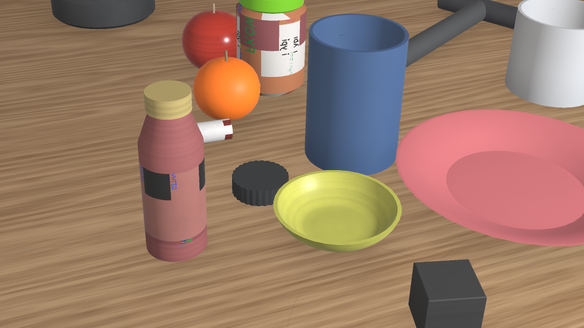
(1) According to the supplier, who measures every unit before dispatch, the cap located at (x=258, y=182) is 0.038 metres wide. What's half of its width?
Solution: 0.019 metres
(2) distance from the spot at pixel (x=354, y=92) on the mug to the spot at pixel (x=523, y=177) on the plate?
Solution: 0.152 metres
